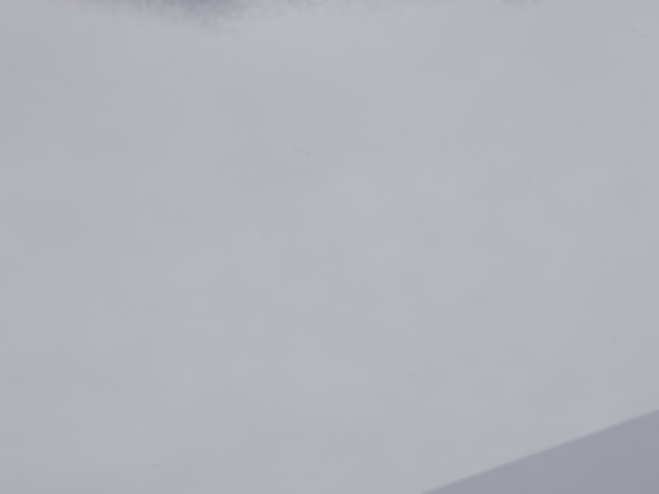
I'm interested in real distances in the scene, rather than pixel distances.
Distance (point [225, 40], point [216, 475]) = 0.299 meters
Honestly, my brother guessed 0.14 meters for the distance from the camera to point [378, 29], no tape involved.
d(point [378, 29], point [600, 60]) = 0.111 meters
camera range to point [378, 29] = 0.303 meters
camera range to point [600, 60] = 0.316 meters
